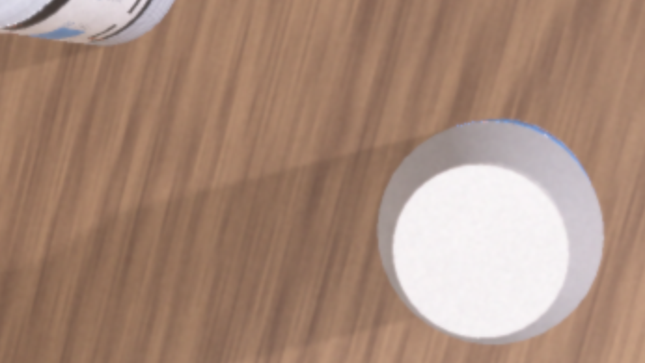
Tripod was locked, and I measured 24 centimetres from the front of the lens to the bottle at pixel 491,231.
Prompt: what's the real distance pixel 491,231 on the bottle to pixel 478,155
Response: 2.6 centimetres

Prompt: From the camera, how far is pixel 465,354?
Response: 35.8 centimetres

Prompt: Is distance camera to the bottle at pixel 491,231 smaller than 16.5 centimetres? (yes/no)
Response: No

